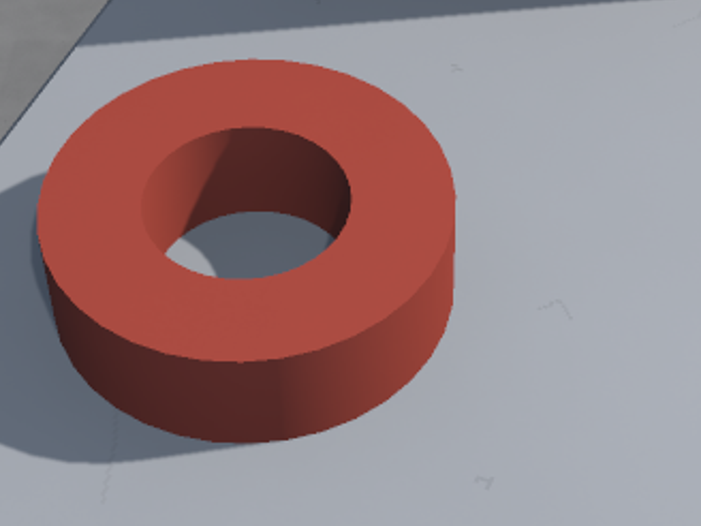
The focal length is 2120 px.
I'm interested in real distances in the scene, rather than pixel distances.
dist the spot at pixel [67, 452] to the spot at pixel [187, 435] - 0.018m
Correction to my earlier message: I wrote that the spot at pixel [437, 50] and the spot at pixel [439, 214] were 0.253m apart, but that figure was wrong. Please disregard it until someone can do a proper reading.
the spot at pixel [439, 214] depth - 0.318m
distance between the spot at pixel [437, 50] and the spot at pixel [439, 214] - 0.061m
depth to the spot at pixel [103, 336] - 0.306m
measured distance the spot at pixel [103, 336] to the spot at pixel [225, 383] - 0.019m
